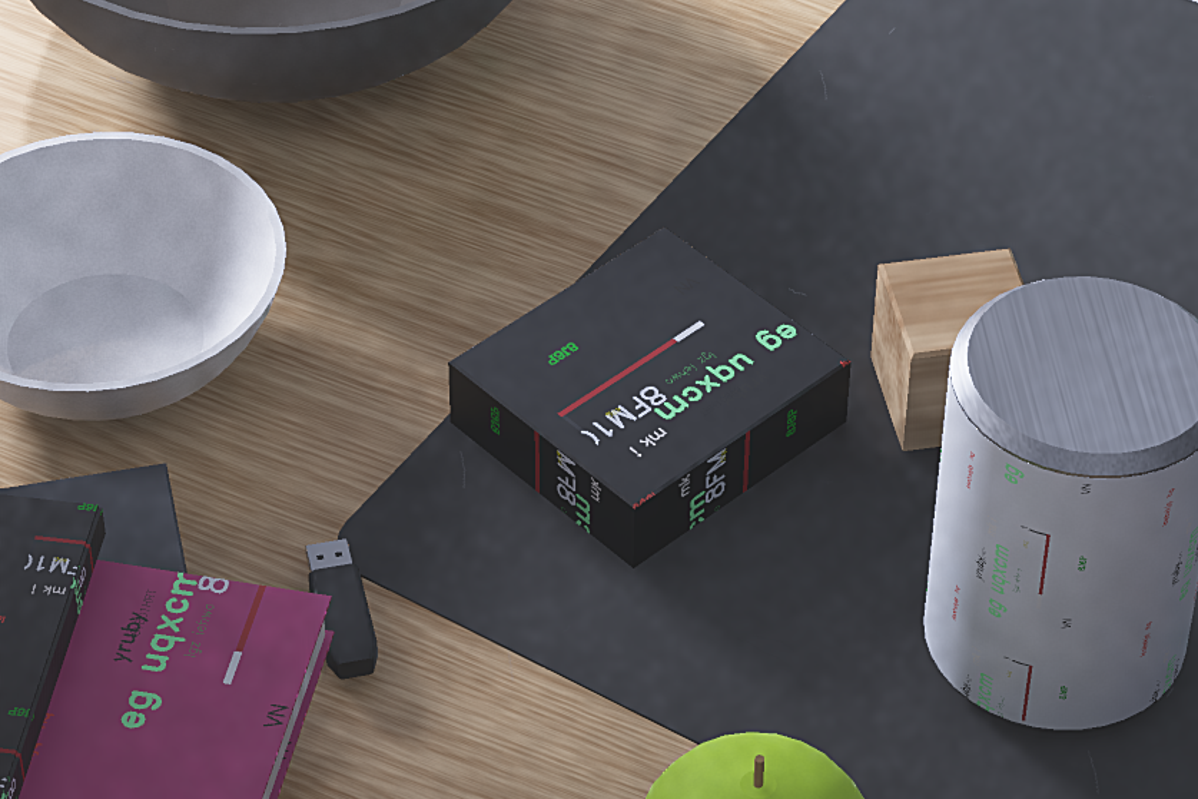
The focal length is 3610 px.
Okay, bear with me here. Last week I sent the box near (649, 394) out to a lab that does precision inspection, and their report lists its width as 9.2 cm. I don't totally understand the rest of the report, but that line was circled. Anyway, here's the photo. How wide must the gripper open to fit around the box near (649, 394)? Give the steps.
Actual size = 9.2 cm (from the question)
No estimate is needed, so the answer is 9.2 cm.
